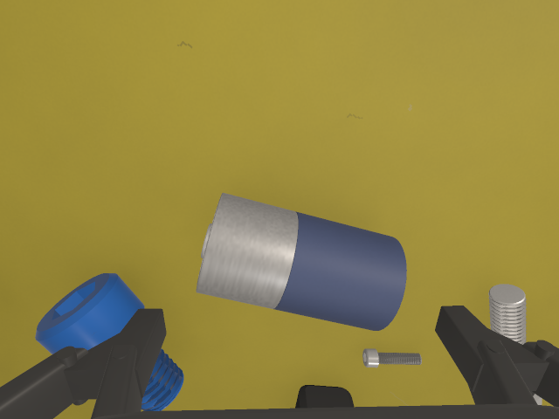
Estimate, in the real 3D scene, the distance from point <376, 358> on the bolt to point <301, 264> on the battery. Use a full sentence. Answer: The vector from point <376, 358> on the bolt to point <301, 264> on the battery has a length of 7.8 cm.
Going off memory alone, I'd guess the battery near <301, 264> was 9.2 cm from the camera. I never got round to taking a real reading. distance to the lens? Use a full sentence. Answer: Relative to the camera, the battery near <301, 264> sits at a depth of 9.7 cm.
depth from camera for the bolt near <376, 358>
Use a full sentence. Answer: The depth of the bolt near <376, 358> is 14.6 cm.
